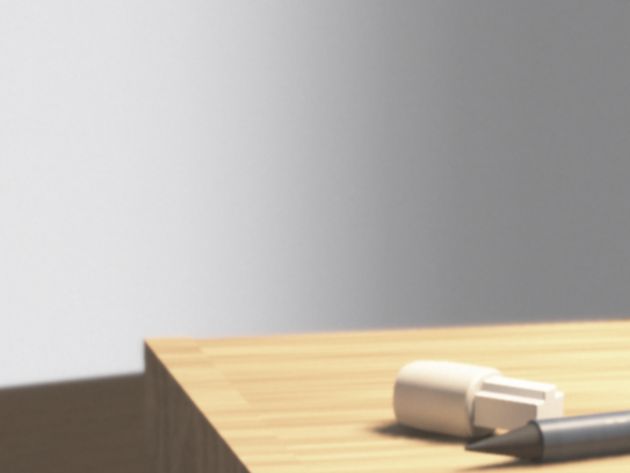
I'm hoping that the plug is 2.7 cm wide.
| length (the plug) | 3.6 cm |
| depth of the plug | 60.1 cm |
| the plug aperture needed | 1.5 cm |
